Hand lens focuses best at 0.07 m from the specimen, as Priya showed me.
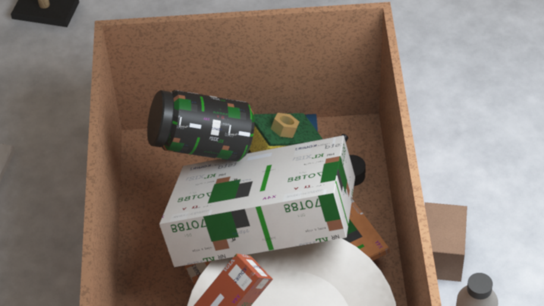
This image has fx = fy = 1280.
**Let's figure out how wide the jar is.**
Approx. 0.08 m.

